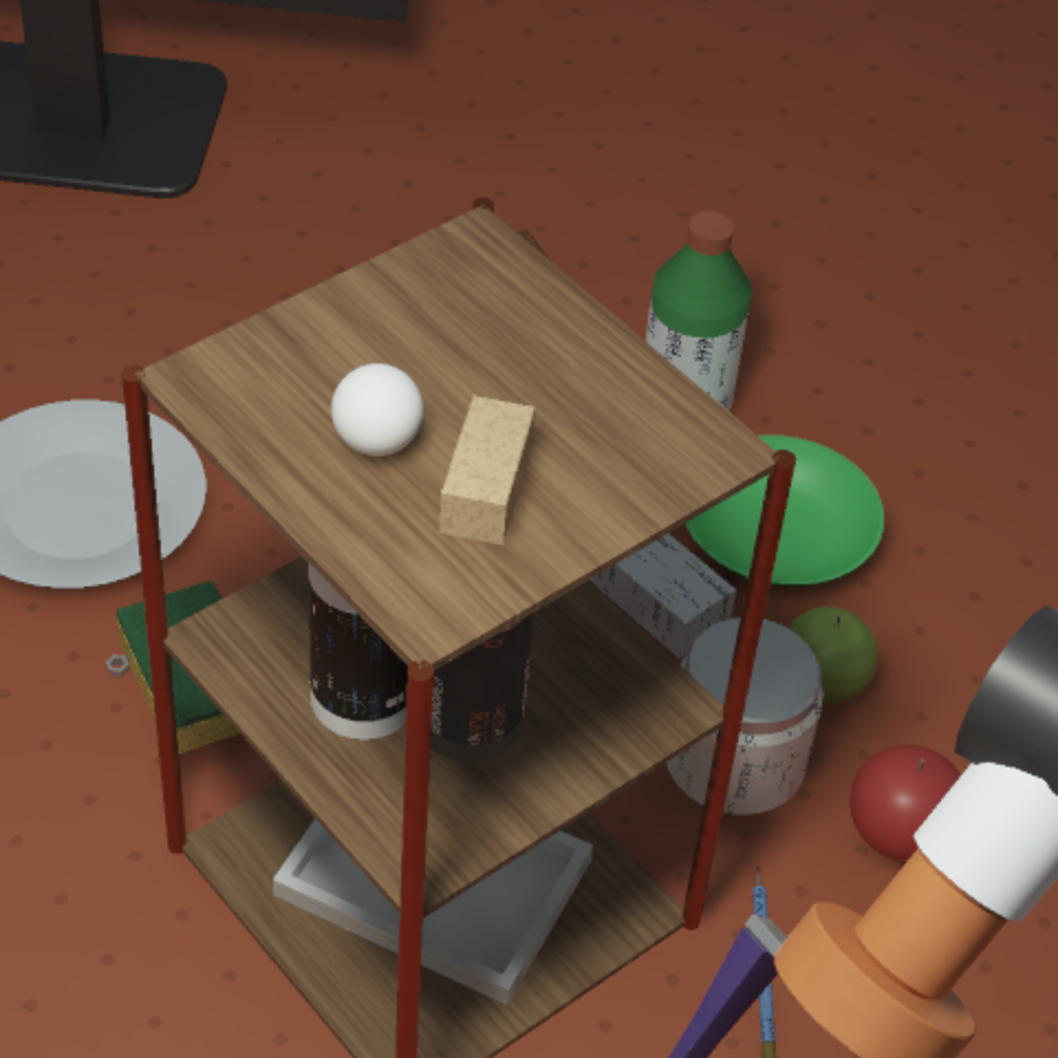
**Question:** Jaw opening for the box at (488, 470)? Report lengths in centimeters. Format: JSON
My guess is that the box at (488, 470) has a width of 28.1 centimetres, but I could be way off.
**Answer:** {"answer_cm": 3.2}

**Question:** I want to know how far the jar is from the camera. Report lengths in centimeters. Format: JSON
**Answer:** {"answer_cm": 137.8}

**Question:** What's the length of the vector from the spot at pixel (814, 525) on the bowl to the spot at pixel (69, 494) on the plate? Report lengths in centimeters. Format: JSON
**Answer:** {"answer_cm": 51.6}

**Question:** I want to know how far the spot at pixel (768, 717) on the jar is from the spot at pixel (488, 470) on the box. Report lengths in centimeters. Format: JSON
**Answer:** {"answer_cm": 39.9}

